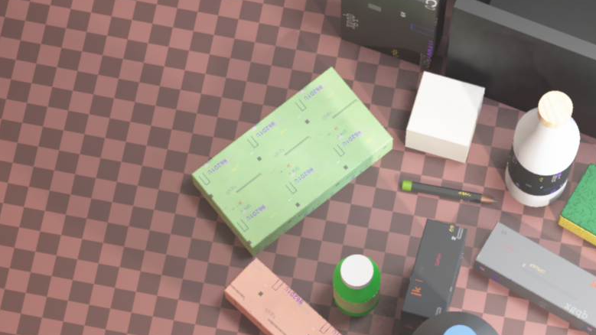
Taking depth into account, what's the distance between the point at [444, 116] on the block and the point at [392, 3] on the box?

0.13 m

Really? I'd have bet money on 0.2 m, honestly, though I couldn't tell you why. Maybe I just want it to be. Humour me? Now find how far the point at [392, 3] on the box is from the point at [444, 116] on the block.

0.13 m

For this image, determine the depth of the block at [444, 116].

2.26 m

